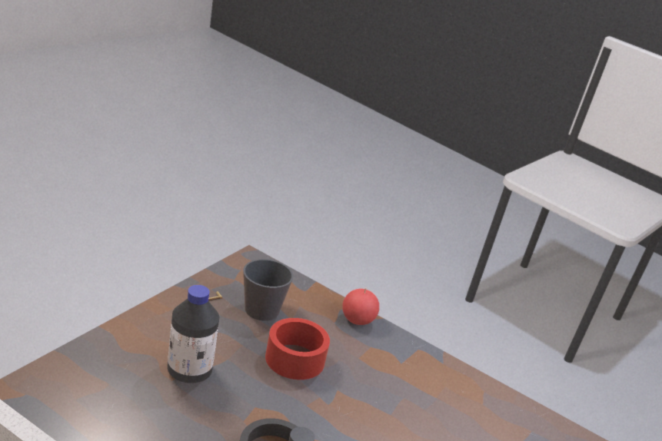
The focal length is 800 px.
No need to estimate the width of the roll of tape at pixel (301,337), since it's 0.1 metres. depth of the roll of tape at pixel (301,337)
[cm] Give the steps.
True size ≈ 10.0 cm, as given
Opposite edges: (268, 343), (326, 354)
Apparent size = √((326 − 268)² + (354 − 343)²) = 59 px
Depth = focal length × true size ÷ apparent size = 800 × 10.0 ÷ 59 = 135.6 cm
